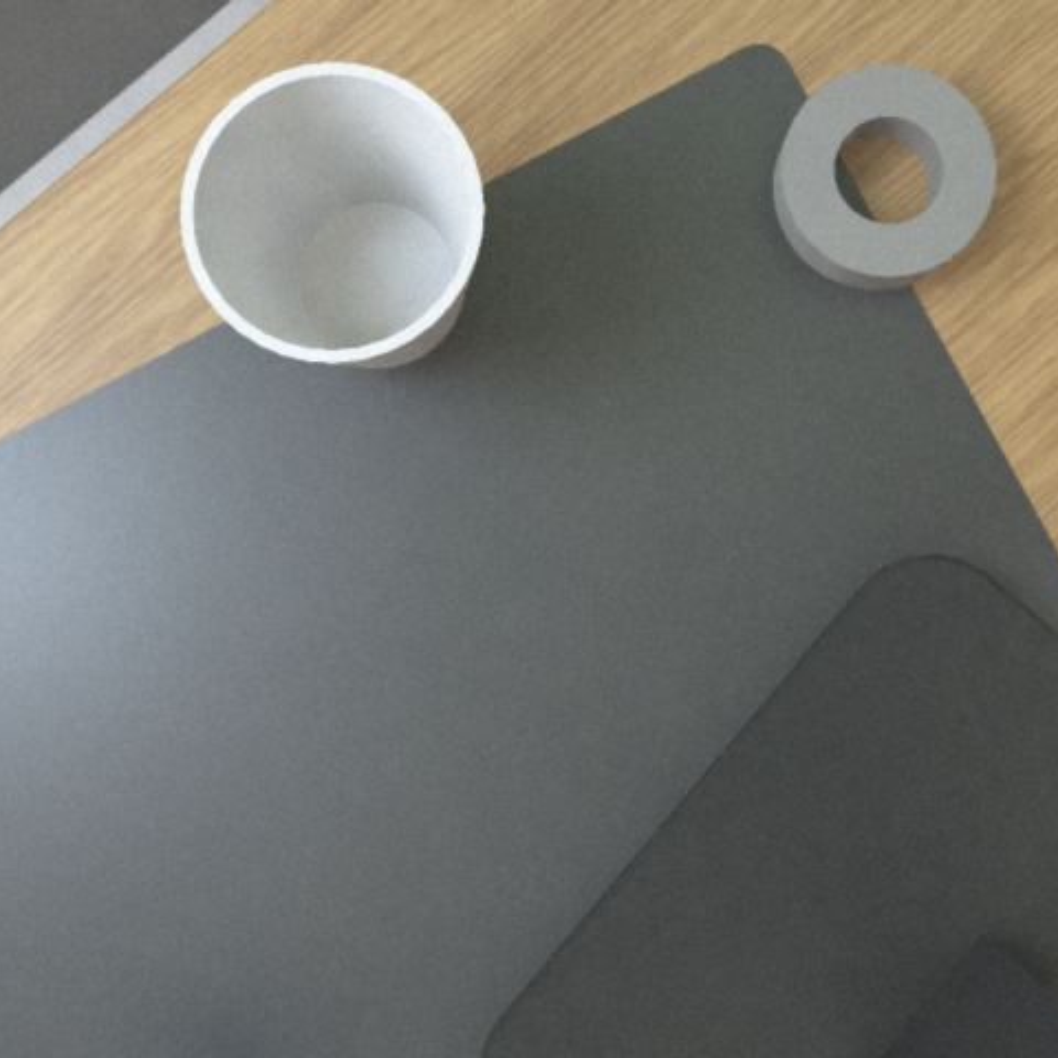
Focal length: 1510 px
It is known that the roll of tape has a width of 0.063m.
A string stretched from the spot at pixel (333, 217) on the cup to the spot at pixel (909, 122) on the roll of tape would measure 0.175m.
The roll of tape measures 0.063m across.
